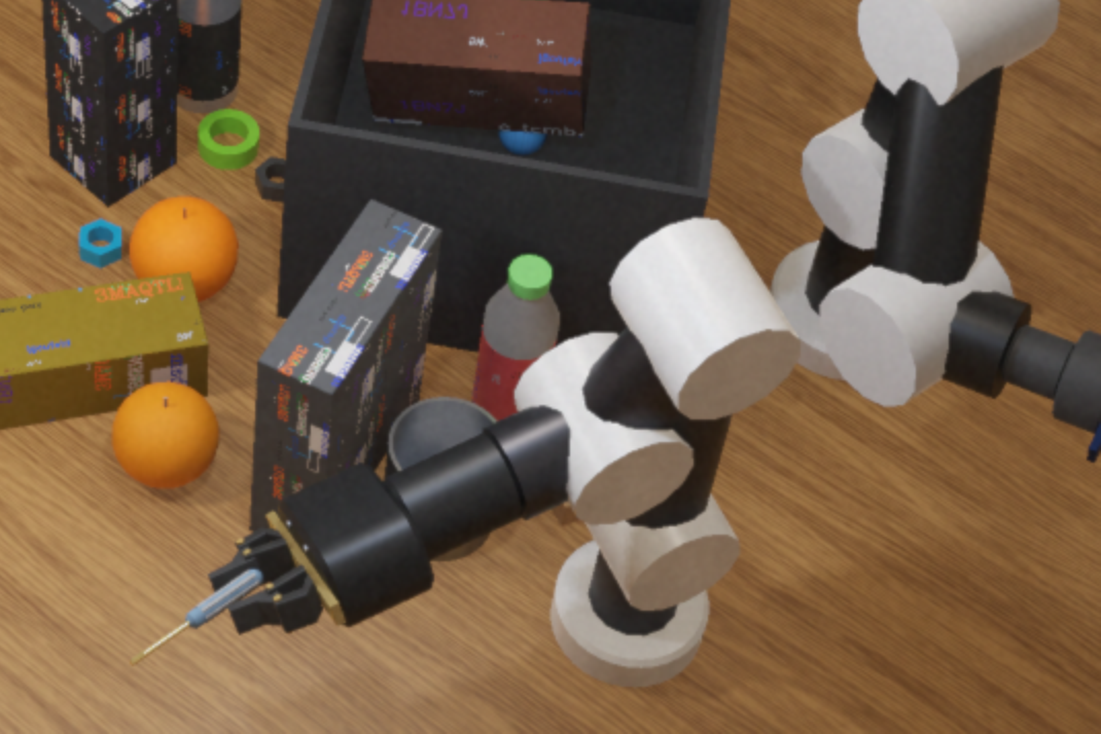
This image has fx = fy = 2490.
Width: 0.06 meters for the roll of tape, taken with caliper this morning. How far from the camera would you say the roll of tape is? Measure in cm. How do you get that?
True size ≈ 6.0 cm (as stated)
Endpoints: (198, 139), (258, 139)
Size in pixels = 258 - 198 = 60 px
Distance = focal length × true size / size in pixels = 2490 × 6.0 / 60 = 249.0 cm
